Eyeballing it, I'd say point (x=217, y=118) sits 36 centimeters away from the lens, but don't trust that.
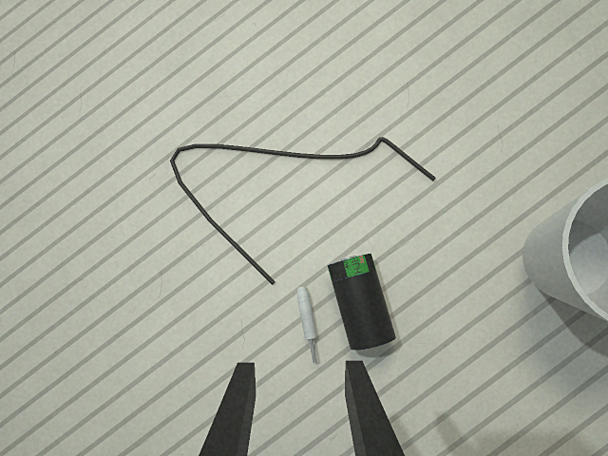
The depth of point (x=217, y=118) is 32.2 centimeters.
